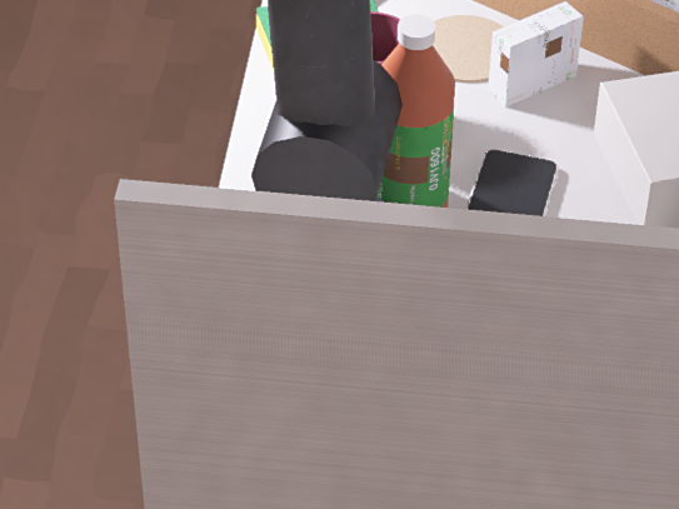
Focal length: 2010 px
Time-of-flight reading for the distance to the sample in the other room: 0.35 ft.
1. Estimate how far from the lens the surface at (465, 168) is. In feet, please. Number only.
5.9
